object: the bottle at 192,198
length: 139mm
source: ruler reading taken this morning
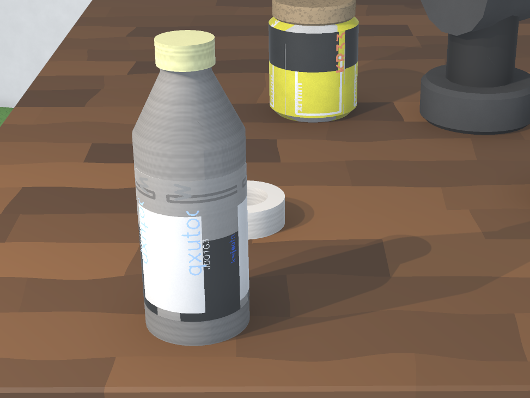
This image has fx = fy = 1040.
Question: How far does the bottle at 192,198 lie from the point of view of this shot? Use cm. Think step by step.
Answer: Physical span = 13.9 cm (your figure)
Opposite edges: (181, 30), (203, 345)
Span in the image = sqrt((203 - 181)^2 + (345 - 30)^2) = 316 px
Depth = focal length * physical span / span in the image = 1040 * 13.9 / 316 = 45.7 cm
